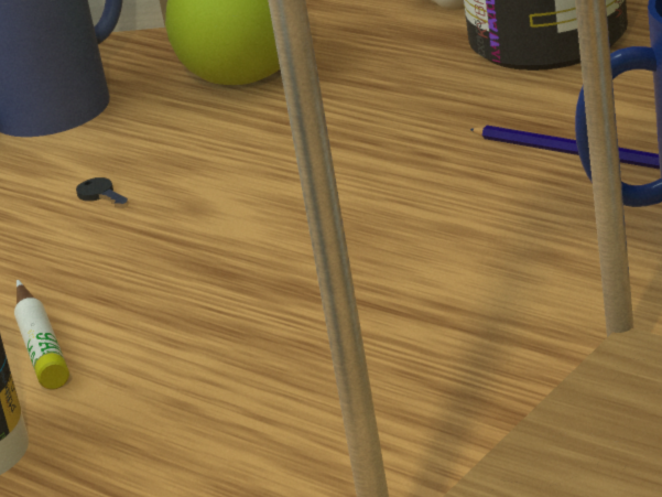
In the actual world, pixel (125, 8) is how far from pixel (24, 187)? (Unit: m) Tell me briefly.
Around 0.196 metres, point to point.
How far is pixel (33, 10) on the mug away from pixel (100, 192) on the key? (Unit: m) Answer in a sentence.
It's about 0.115 metres.
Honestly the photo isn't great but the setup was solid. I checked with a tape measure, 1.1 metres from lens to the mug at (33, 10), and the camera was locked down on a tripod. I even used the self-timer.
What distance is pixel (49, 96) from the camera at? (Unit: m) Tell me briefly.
1.124 metres from the camera.
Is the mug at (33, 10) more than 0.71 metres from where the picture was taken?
yes
